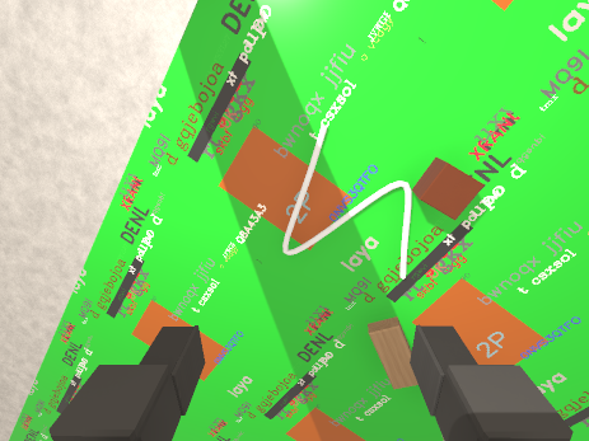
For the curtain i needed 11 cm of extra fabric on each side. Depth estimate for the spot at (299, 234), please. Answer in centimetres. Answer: 28.7
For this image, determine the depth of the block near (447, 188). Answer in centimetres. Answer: 21.7
